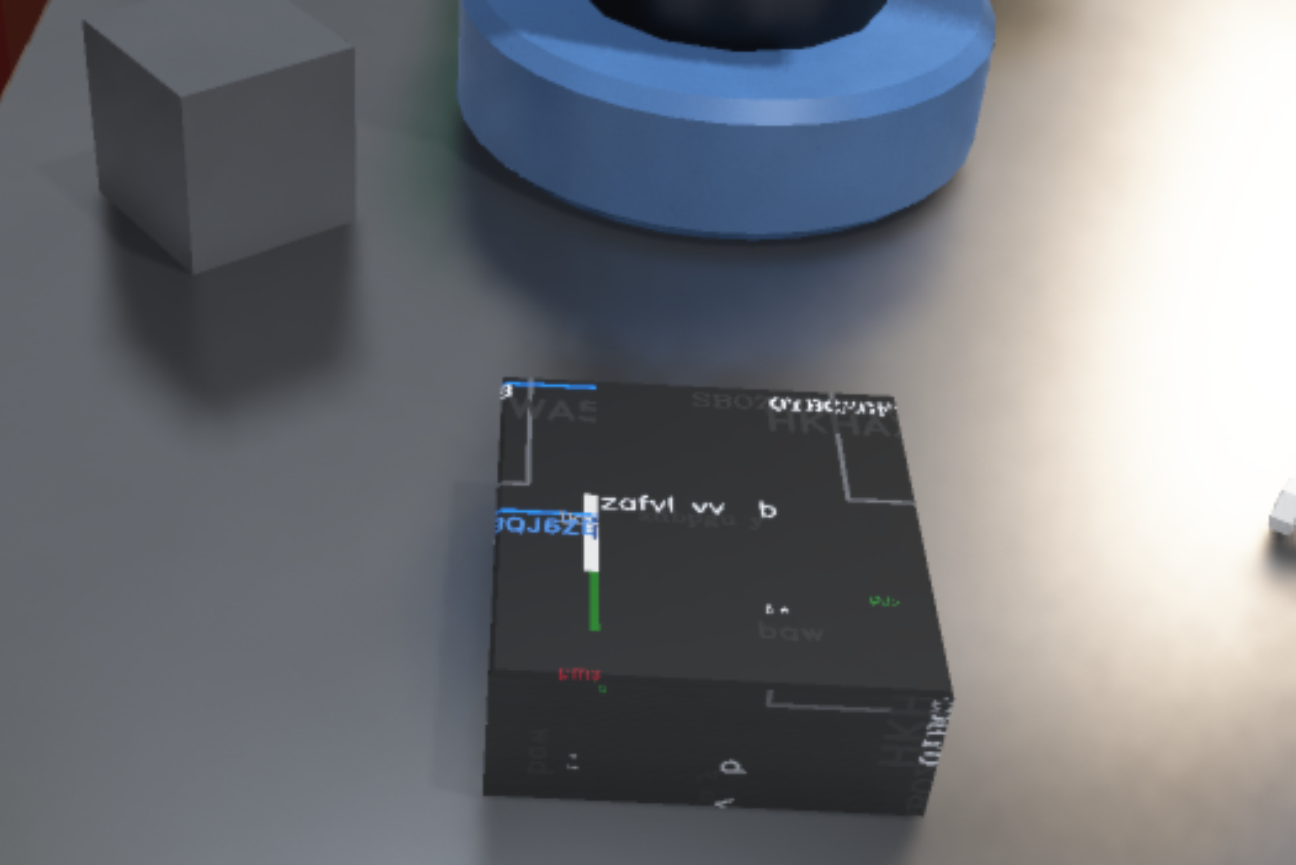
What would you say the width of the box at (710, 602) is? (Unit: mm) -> 71
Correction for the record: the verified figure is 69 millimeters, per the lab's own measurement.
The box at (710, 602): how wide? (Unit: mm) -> 69
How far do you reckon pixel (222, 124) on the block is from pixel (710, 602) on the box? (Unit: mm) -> 164
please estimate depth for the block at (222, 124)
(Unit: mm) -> 416
